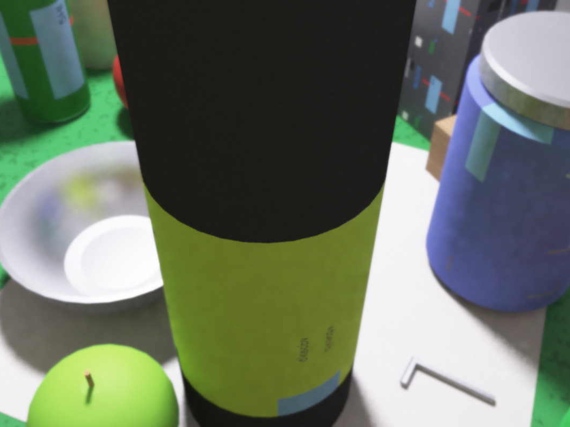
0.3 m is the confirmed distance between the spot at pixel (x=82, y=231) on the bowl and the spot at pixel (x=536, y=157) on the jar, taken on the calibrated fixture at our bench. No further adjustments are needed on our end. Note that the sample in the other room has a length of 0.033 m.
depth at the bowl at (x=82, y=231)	0.453 m.
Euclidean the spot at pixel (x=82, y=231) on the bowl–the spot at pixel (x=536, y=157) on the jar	0.3 m.
